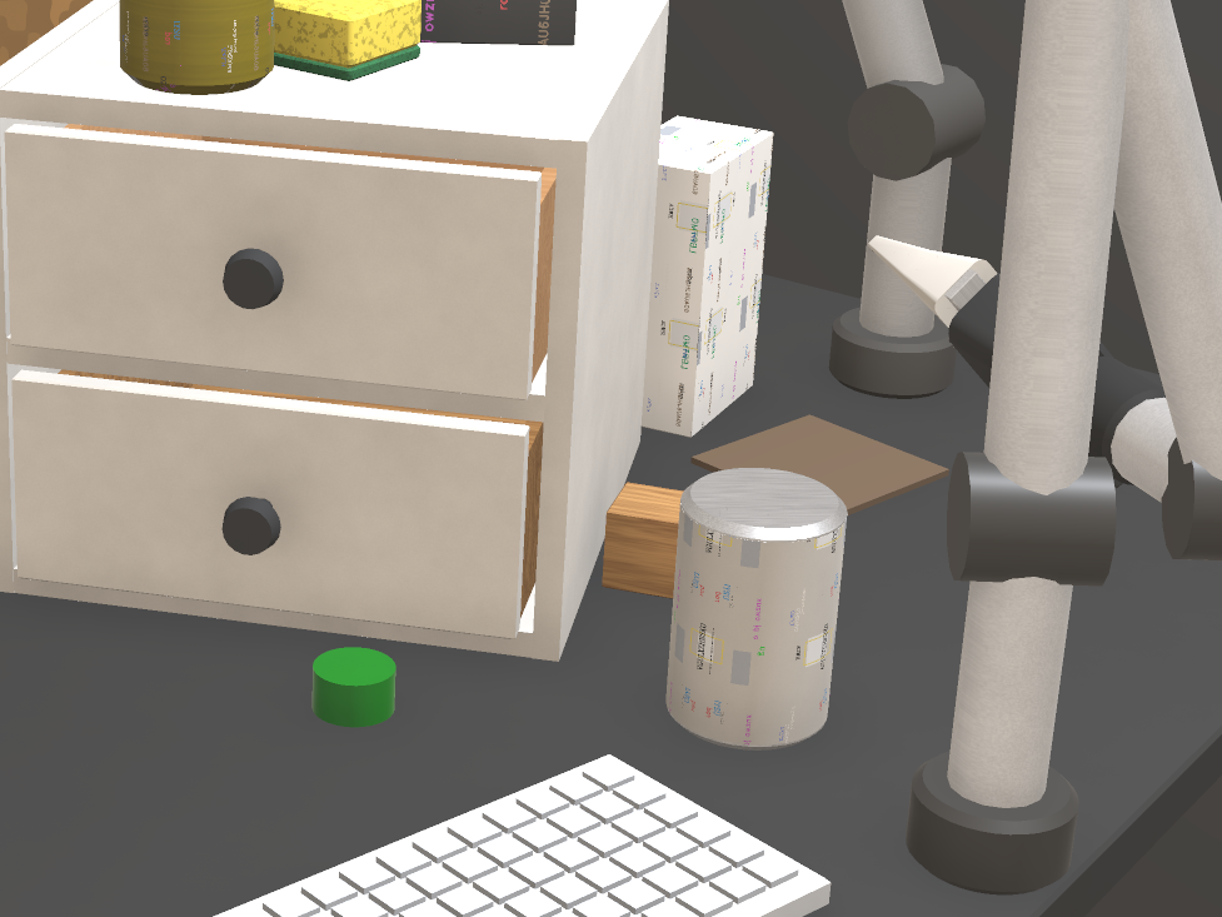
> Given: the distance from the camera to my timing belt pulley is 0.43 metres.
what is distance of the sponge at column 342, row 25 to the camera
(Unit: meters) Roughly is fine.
1.3 metres.
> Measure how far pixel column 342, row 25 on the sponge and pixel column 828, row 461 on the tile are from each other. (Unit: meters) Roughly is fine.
0.4 metres.
